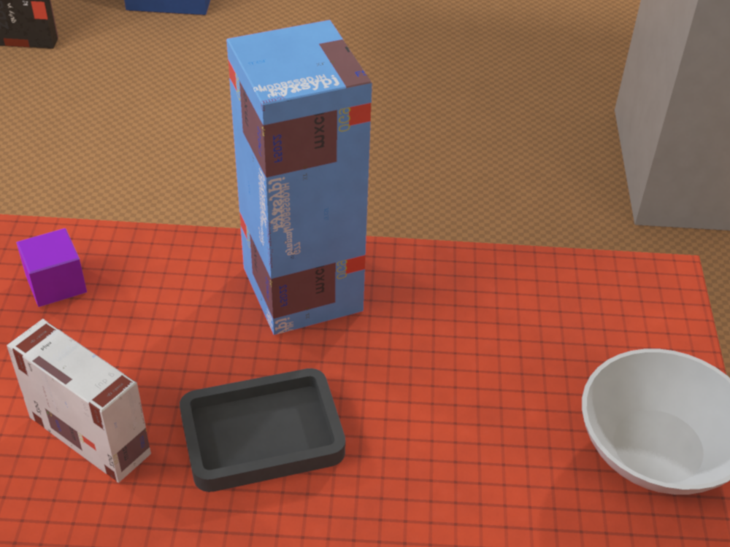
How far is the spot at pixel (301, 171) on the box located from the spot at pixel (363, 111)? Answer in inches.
2.2 in or so.
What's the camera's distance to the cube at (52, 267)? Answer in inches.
30.6 in, roughly.
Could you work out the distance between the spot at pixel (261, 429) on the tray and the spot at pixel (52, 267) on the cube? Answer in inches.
Roughly 7.8 in in a straight line.
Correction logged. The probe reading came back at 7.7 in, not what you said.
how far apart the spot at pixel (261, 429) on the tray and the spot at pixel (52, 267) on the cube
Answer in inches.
7.7 in
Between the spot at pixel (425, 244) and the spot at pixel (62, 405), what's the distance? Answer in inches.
Straight line: 12.3 in.
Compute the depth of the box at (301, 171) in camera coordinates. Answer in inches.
26.6 in.
